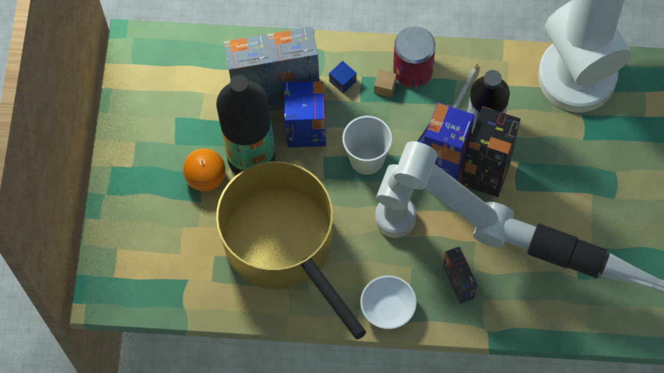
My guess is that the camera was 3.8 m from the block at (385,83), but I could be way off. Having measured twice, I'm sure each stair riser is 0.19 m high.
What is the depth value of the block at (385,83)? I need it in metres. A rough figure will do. 2.9
